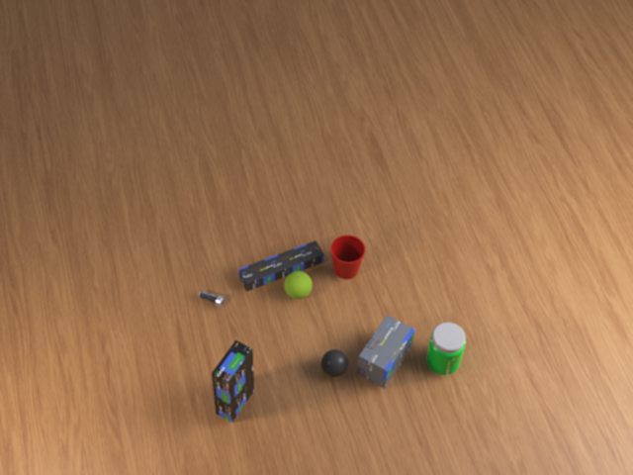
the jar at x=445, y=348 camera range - 212 centimetres
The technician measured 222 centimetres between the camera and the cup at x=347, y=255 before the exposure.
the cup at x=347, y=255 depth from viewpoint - 222 centimetres
